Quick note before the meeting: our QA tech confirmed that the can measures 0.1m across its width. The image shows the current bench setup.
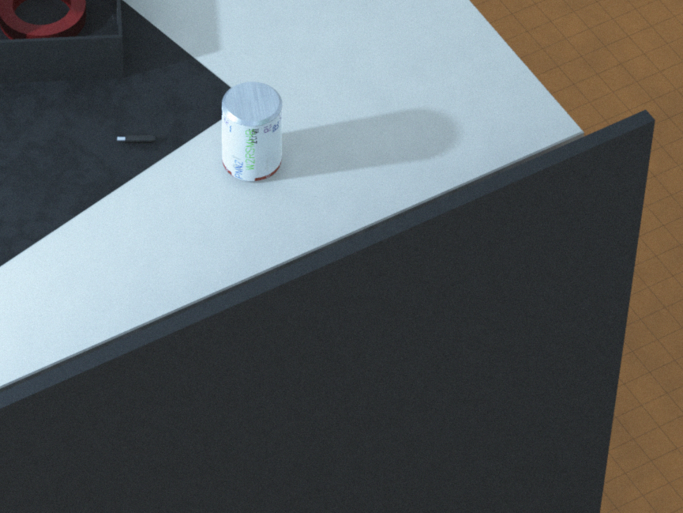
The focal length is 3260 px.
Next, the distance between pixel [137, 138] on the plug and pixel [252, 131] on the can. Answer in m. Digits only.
0.25
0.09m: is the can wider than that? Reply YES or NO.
YES.
